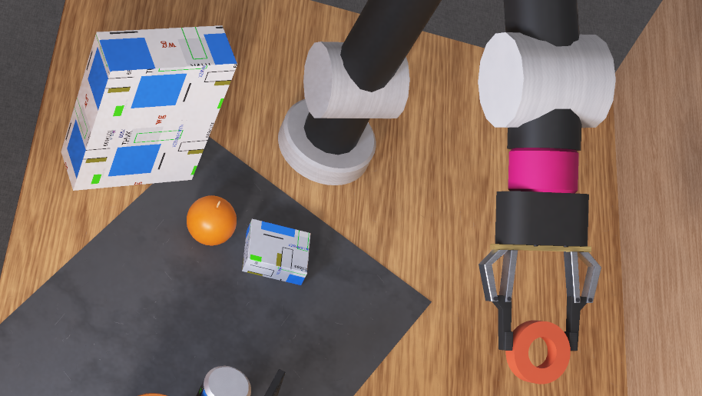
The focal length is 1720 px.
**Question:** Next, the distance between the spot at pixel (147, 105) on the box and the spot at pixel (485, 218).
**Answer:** About 0.52m.

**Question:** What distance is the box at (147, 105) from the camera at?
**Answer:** About 2.02m.

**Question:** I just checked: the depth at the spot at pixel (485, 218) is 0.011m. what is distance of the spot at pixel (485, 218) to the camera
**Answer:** Roughly 2.3m. The 0.011m figure must have the wrong number or unit.

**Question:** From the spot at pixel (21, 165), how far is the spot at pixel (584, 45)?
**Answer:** About 1.77m.

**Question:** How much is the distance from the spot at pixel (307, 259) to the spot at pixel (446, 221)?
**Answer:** About 0.24m.

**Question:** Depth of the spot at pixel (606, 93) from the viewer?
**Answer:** About 1.74m.

